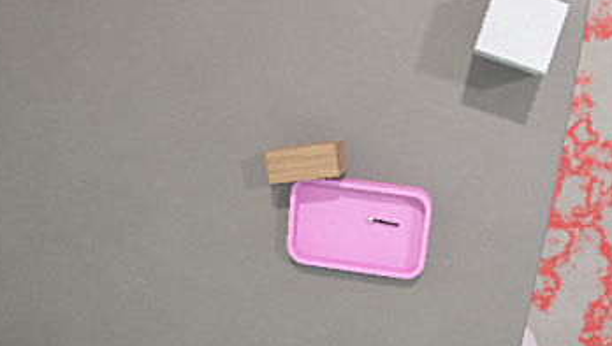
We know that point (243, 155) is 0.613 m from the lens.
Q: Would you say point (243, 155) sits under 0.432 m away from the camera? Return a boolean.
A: False
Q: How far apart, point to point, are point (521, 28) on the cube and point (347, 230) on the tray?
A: 0.26 m
